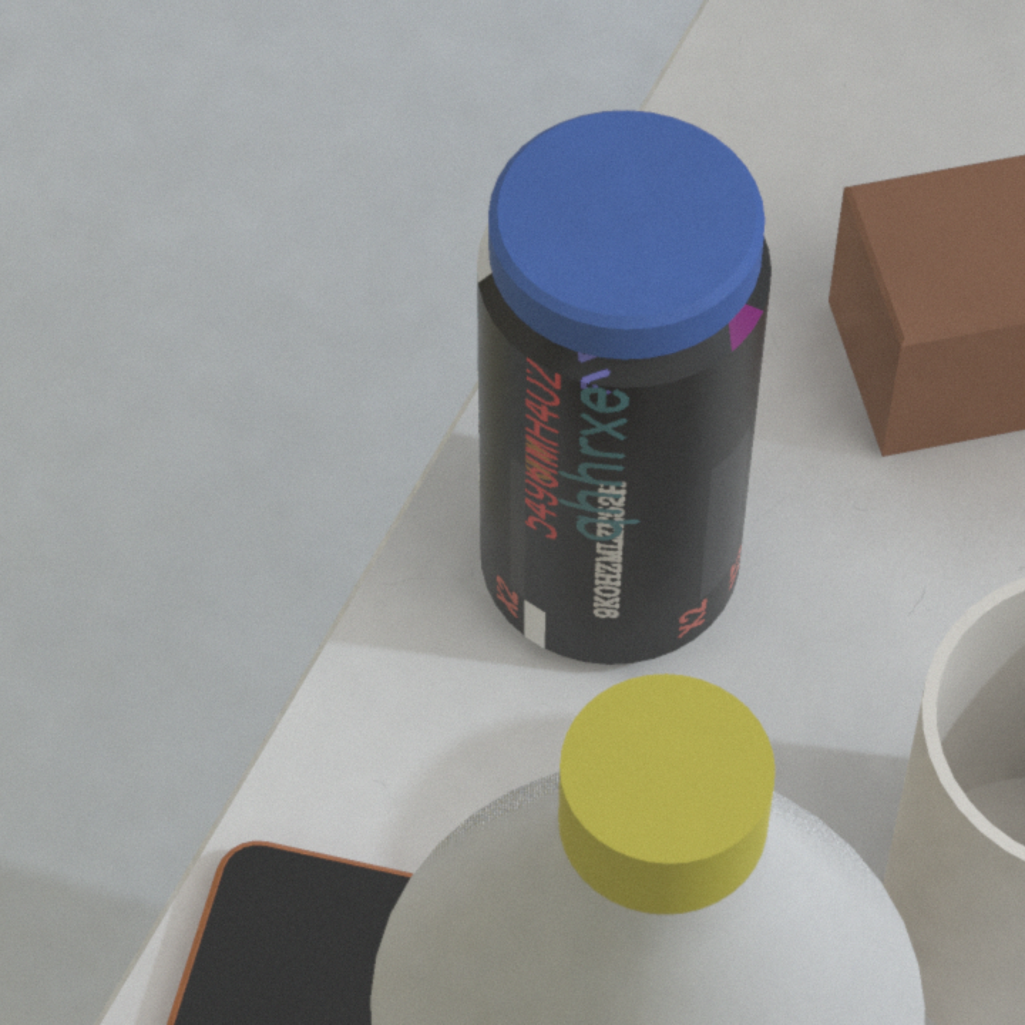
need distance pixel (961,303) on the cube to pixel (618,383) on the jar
Approximately 5.5 in.

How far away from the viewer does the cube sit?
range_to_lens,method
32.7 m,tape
Roughly 32.7 in. The 32.7 m figure must have the wrong number or unit.

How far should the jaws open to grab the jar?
Maybe 2.5 in.

